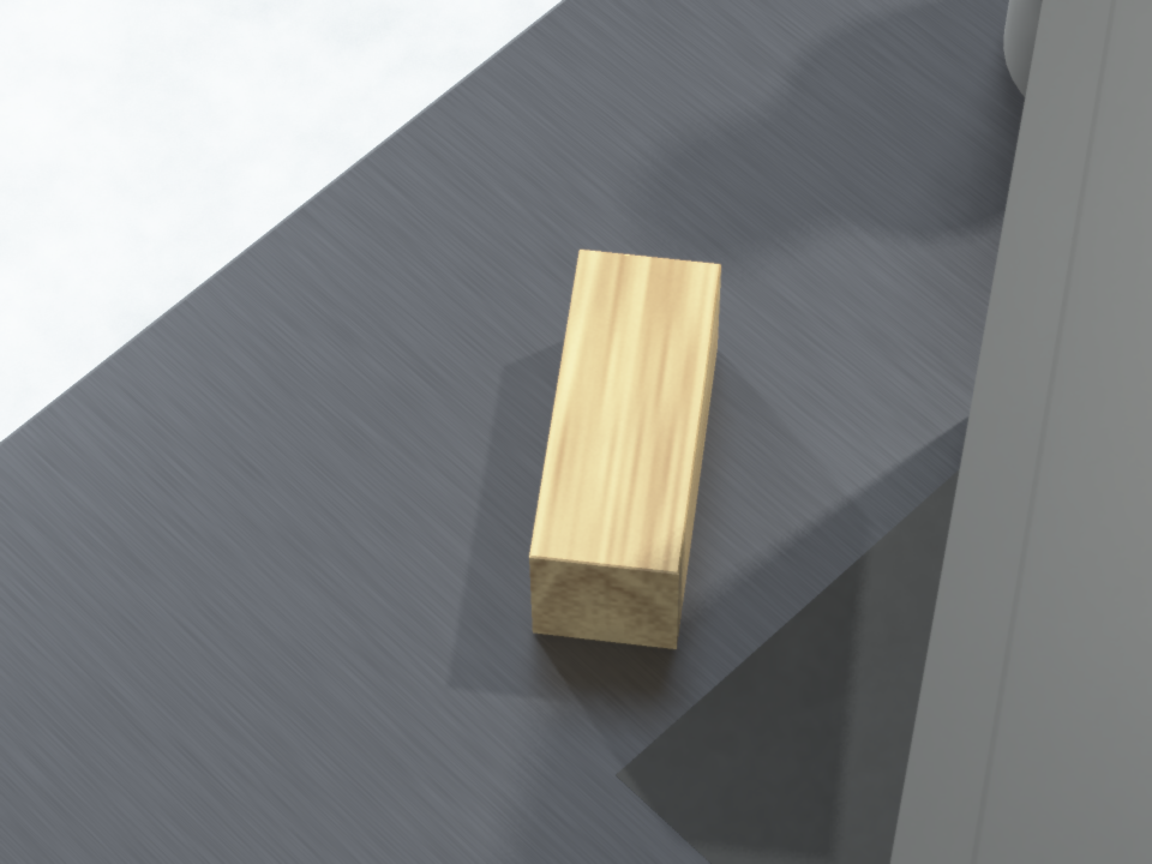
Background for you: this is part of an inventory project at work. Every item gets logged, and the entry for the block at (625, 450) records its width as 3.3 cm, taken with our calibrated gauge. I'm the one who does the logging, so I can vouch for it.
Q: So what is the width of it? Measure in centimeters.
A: 3.3
